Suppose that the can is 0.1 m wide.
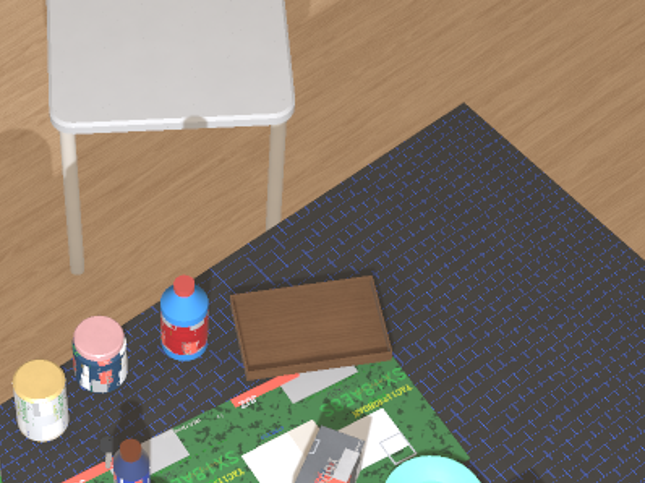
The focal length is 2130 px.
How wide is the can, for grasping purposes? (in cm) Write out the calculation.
Real size: about 10.0 cm, as given
There's nothing to calculate: the width is 10.0 cm.
